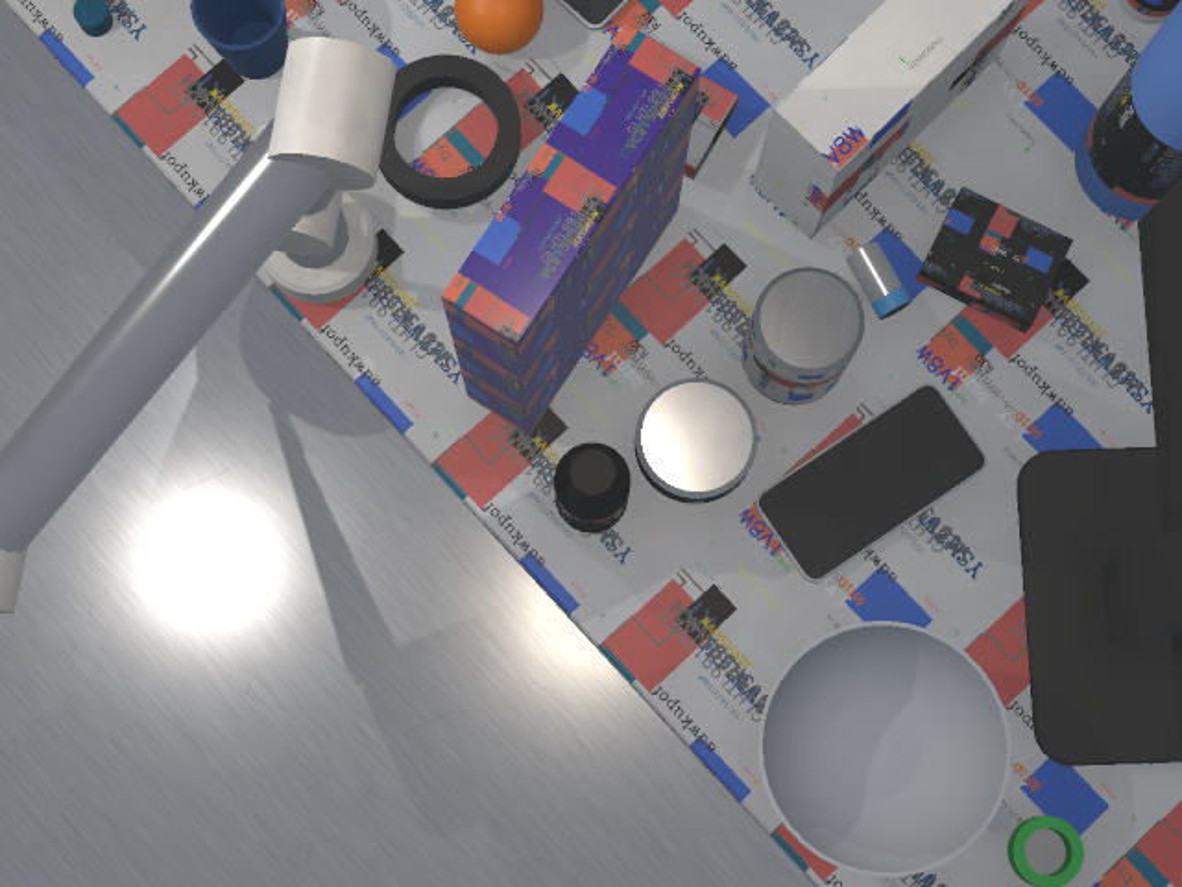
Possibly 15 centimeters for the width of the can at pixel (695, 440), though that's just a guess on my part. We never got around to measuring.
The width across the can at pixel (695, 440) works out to 8.4 centimeters.
